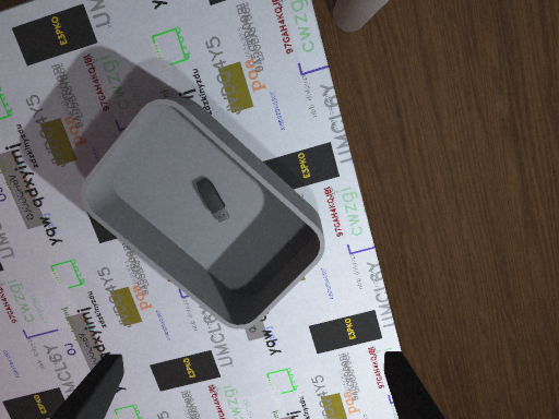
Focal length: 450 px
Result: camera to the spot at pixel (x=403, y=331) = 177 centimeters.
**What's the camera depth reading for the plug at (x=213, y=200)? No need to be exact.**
around 61 centimeters

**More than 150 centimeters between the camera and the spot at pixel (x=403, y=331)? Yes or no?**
yes

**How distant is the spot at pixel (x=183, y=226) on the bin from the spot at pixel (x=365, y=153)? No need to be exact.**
around 109 centimeters

